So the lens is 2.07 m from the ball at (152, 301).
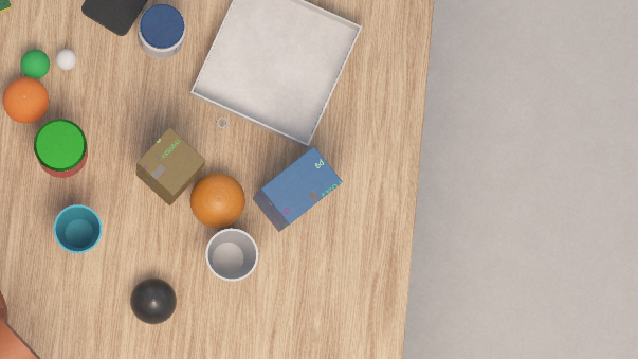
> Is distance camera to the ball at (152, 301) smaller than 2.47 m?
Yes
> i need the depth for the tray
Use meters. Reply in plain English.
2.14 m.
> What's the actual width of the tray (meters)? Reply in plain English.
0.14 m
